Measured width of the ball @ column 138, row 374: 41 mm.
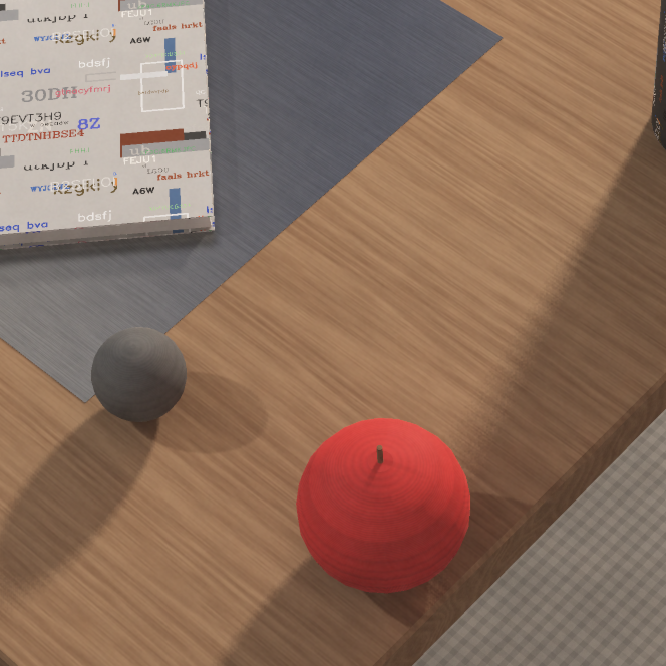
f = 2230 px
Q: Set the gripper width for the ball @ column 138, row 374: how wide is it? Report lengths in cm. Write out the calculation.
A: Actual span = 4.1 cm, as given
Answer: 4.1 cm
